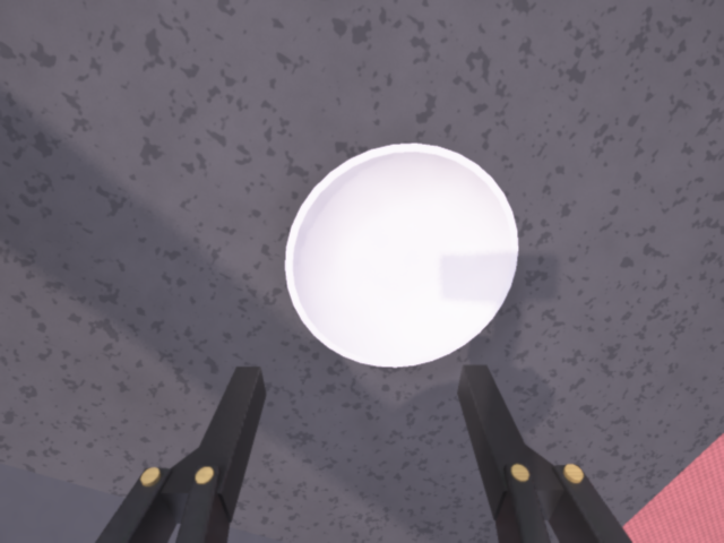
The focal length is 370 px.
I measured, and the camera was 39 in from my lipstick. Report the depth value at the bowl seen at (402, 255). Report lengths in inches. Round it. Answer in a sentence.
The bowl seen at (402, 255) sits about 8 in away.
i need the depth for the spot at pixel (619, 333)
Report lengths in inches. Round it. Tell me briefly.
Somewhere near 9 in.
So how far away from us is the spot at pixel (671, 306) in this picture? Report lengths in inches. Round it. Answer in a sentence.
I'd say 9 in.
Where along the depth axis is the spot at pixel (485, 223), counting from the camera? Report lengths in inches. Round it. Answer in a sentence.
The camera is 7 in from the spot at pixel (485, 223).
